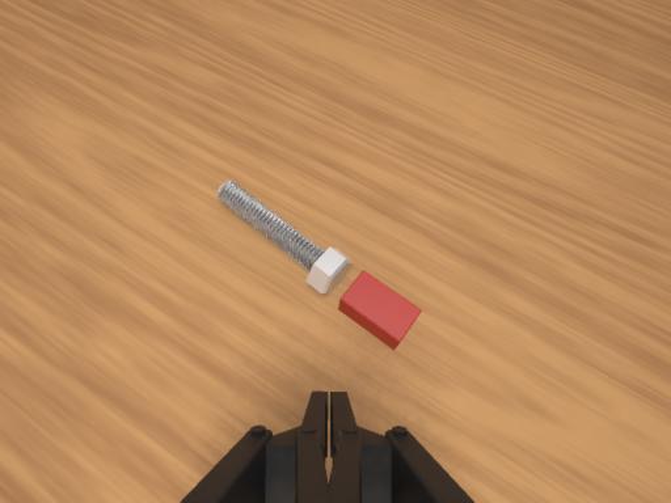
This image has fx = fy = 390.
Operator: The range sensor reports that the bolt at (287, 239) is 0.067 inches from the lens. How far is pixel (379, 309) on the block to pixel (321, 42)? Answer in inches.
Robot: 12.6 inches
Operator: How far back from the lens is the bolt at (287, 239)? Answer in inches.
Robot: 0.067 inches can't be right. It looks like about 11.5 inches.
